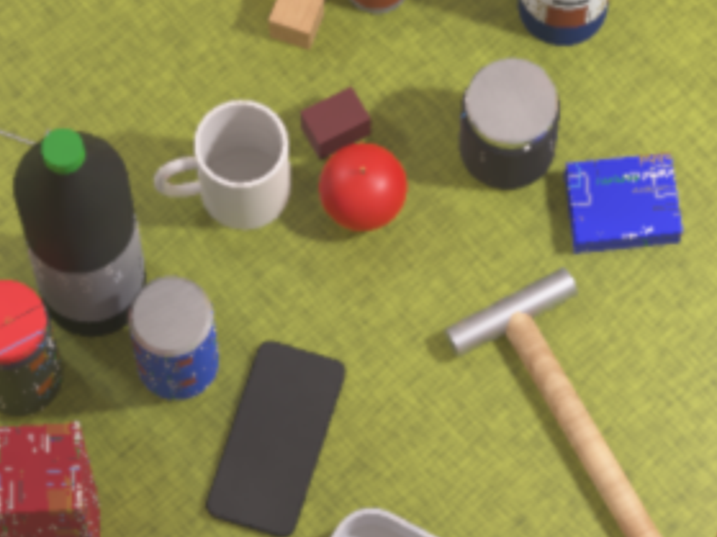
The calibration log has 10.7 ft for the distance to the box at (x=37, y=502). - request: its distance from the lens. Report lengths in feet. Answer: 10.7
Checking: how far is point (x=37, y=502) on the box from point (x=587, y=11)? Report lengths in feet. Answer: 2.7
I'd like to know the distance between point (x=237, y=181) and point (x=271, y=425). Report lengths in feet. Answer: 0.9
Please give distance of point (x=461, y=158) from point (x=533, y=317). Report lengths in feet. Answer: 0.6
